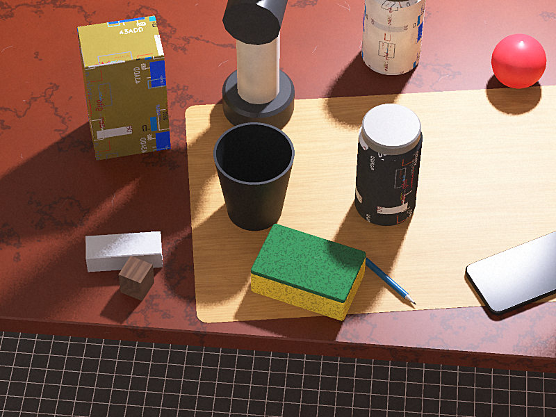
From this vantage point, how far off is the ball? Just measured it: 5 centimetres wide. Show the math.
Real span = 5.0 cm (your figure)
Opposite edges: (494, 48), (542, 73)
Span in pixels = √((542 − 494)² + (73 − 48)²) = 54 px
Focal length ≈ 1700 px
Distance = focal length × real span ÷ span in pixels = 1700 × 5.0 ÷ 54 = 157.4 cm
